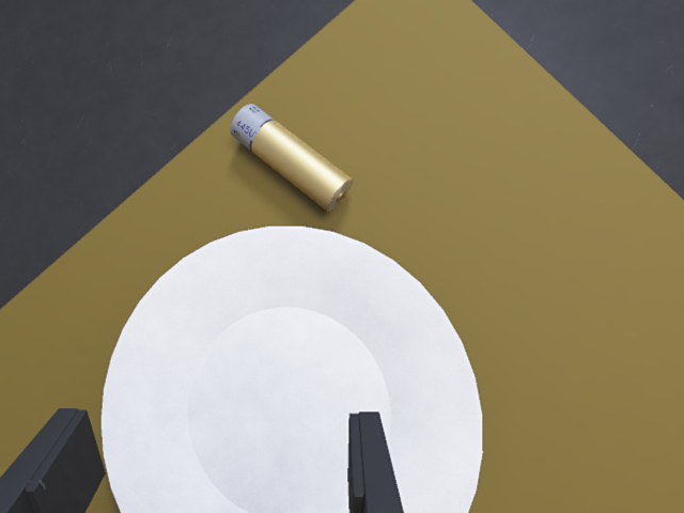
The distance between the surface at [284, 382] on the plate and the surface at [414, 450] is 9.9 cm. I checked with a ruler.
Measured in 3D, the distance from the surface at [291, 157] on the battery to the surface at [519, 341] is 20.2 cm.
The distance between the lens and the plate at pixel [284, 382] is 33.1 cm.
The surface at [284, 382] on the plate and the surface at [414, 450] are 9.9 cm apart.
